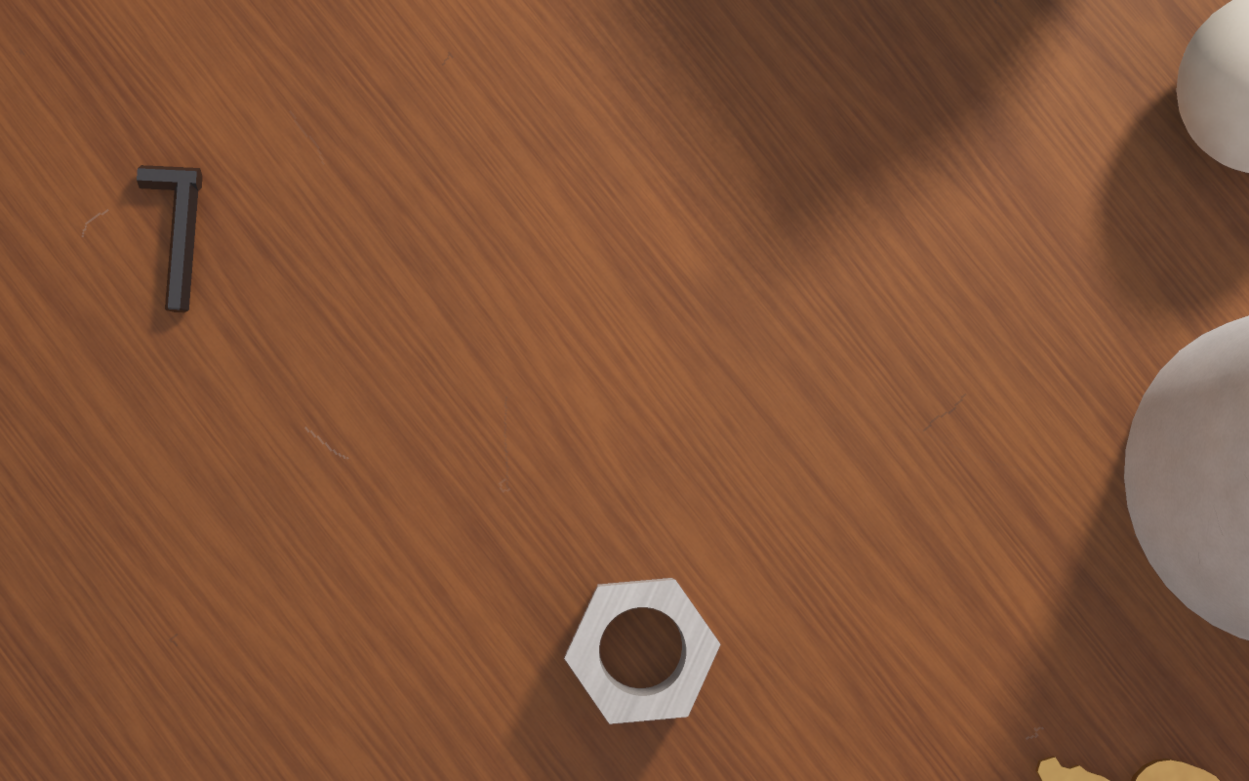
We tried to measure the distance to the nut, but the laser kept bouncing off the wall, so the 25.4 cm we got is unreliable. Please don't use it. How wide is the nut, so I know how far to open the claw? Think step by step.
Depth ≈ 33.4 cm
Edge pixels: (580, 623), (704, 679)
Size in pixels = sqrt((704 - 580)^2 + (679 - 623)^2) = 136 px
Focal length ≈ 1410 px
Actual size = depth * size in pixels / focal length = 33.4 * 136 / 1410 = 3.2 cm
